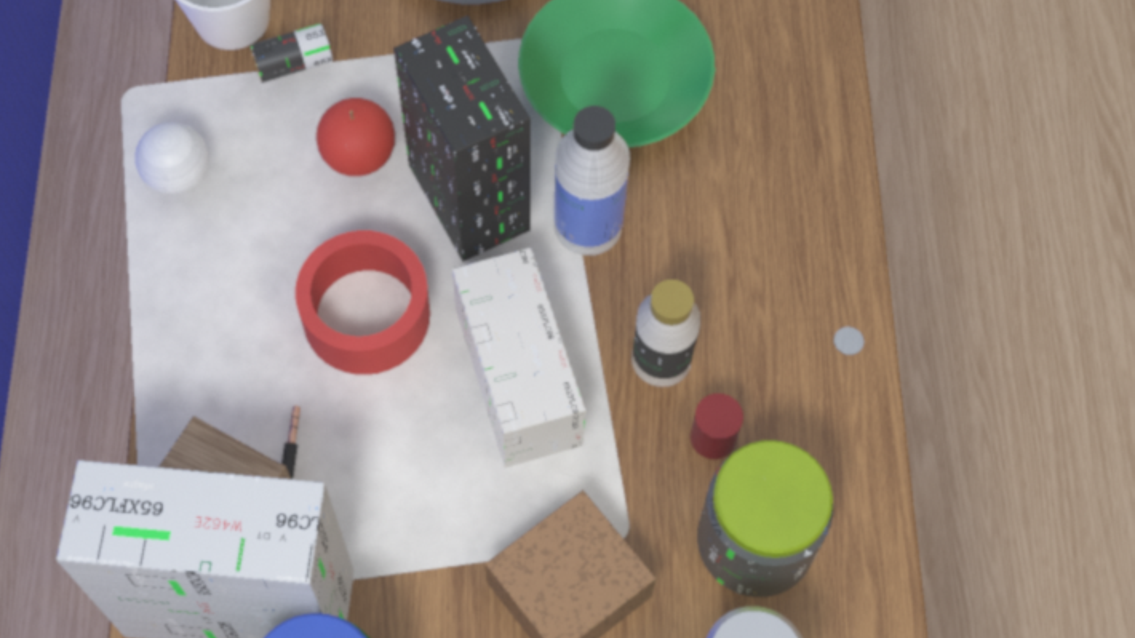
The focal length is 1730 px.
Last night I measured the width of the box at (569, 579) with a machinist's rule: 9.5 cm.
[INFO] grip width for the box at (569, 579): 9.5 cm
